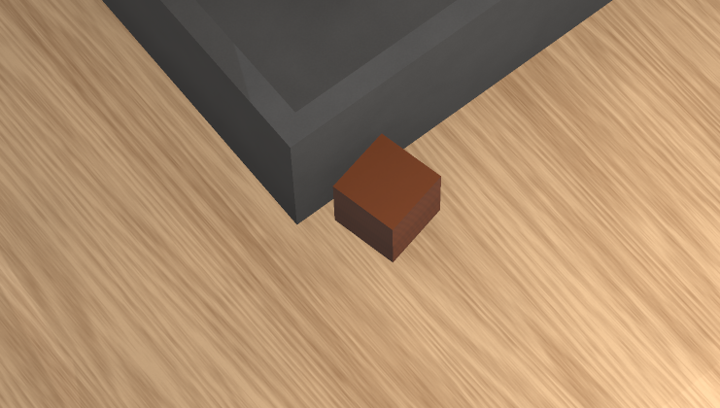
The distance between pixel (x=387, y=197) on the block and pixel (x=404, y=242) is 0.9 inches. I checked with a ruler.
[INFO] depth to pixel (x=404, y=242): 34.1 inches.
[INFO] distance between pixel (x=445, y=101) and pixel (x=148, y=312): 5.1 inches.
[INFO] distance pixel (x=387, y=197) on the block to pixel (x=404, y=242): 0.9 inches.
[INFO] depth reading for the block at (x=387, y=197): 33.5 inches.
